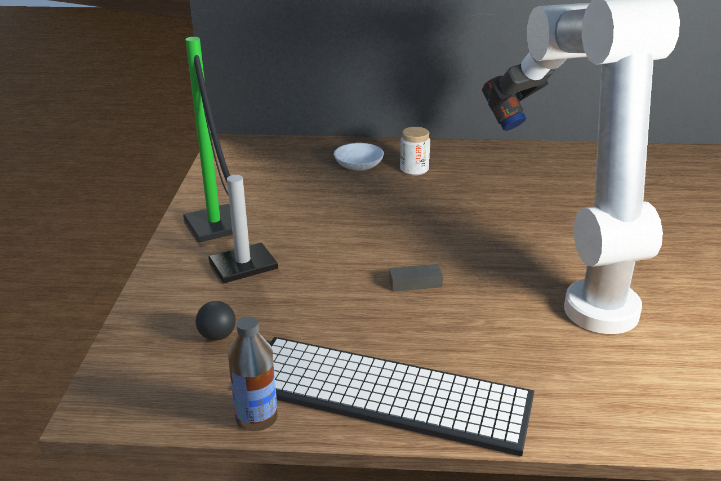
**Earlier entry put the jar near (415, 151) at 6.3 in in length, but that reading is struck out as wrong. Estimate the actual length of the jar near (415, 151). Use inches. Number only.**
4.5

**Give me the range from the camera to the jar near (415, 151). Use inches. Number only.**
70.7

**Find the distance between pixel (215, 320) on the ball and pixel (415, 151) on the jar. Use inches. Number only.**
28.6

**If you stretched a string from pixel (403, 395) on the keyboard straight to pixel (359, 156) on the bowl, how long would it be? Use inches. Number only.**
34.2

